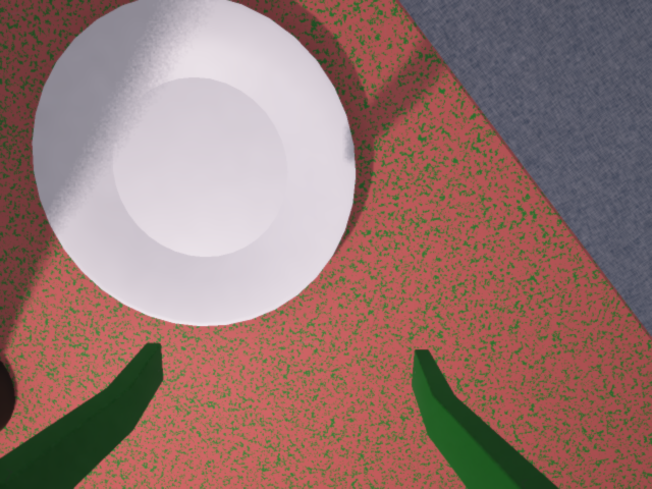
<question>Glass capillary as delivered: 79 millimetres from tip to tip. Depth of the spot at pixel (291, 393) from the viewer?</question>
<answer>334 millimetres</answer>
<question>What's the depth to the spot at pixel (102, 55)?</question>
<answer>275 millimetres</answer>
